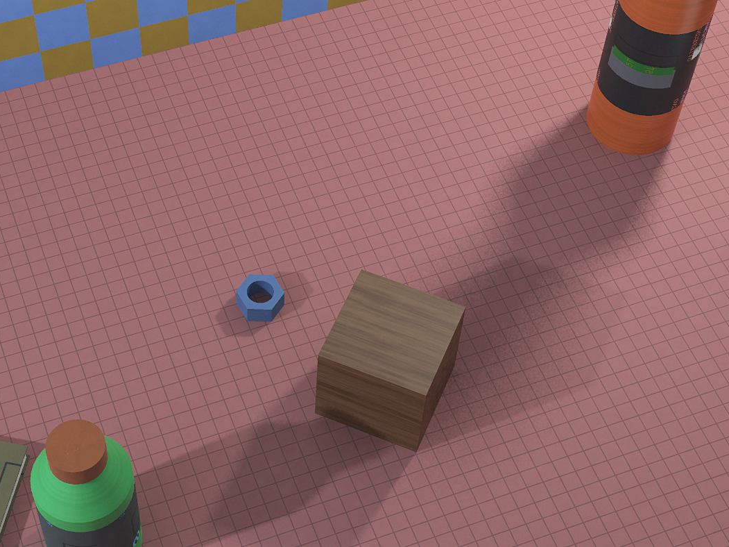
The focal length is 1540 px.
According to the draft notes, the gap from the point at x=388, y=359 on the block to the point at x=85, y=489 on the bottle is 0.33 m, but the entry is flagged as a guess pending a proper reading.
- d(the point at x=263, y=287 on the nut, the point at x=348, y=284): 0.054 m
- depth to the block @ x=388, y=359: 0.858 m
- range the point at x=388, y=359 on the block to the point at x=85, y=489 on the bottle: 0.185 m
